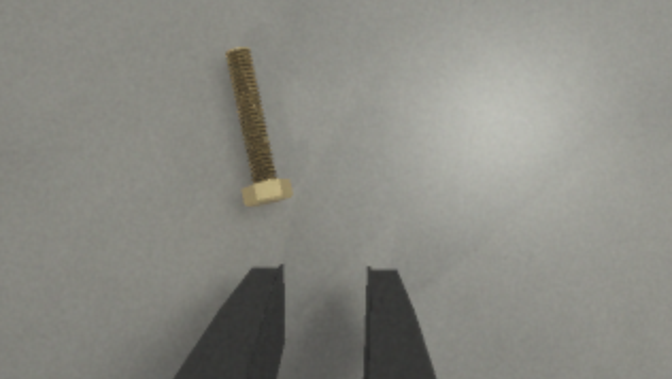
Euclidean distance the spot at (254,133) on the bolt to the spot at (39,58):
4 centimetres
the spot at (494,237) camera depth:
14 centimetres
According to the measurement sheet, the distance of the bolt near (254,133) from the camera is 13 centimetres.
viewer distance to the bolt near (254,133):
13 centimetres
